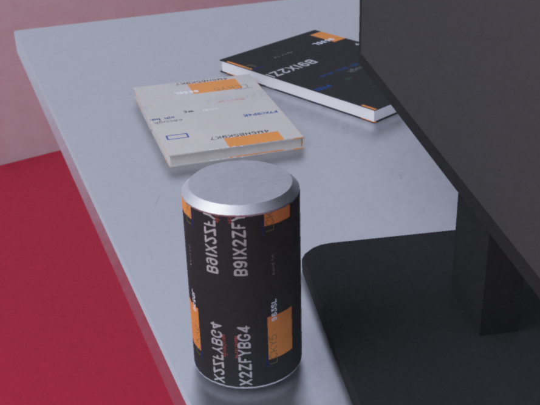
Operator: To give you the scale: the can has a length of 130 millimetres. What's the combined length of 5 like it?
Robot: 650 millimetres
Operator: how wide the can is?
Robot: approx. 63 millimetres
